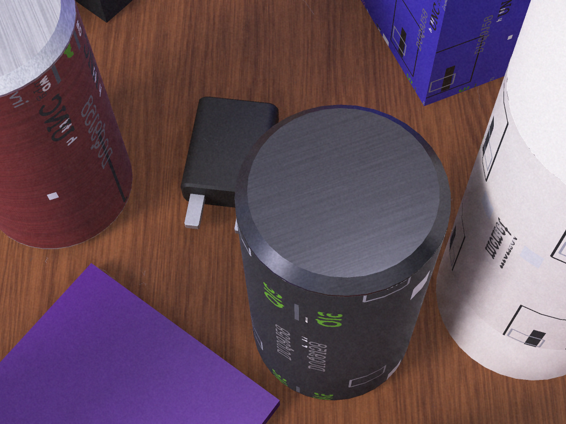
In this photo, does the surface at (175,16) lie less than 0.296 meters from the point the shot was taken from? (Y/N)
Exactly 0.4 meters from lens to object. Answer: N
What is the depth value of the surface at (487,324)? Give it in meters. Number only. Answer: 0.295
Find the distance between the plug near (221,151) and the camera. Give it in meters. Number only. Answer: 0.35
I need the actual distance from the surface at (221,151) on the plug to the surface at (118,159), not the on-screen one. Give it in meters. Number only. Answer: 0.041
